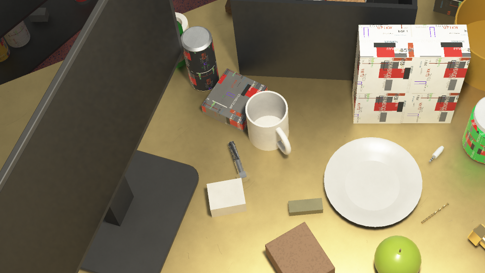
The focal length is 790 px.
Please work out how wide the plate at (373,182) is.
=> Around 16 centimetres across.
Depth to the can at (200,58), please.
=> Its depth is about 134 centimetres.
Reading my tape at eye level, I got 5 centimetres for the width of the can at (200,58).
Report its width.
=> 5 centimetres
